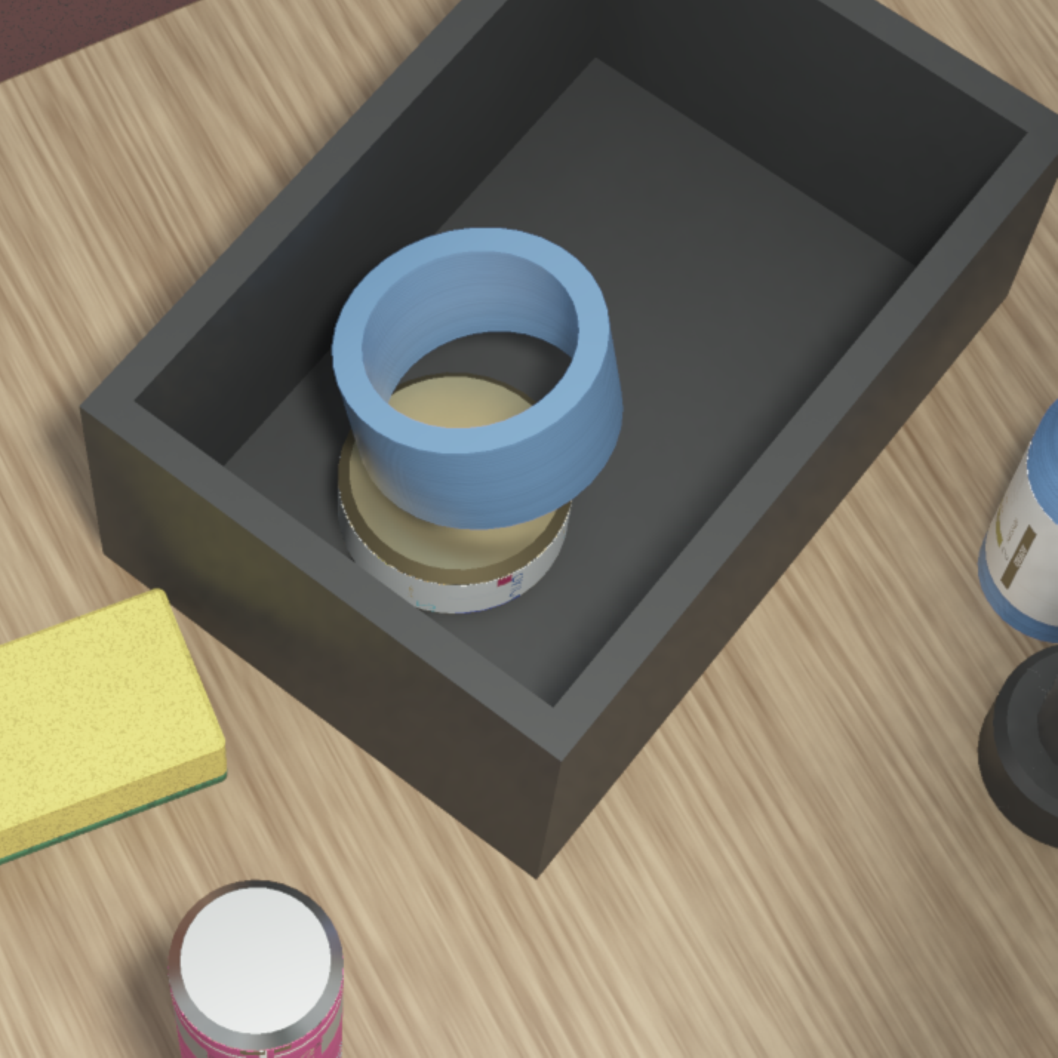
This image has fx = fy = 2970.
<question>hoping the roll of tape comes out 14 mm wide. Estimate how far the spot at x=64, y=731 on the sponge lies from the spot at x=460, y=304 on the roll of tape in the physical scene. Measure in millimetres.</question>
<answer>210 mm or so.</answer>
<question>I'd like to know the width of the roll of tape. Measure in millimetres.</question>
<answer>94 mm, roughly.</answer>
